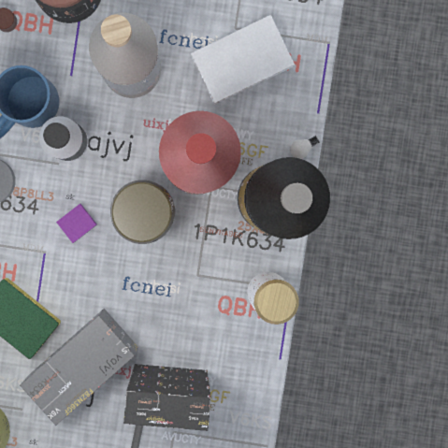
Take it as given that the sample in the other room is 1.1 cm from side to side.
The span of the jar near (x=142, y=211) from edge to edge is 7.6 cm.
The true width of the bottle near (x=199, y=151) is 8.7 cm.
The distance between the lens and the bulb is 129.1 cm.
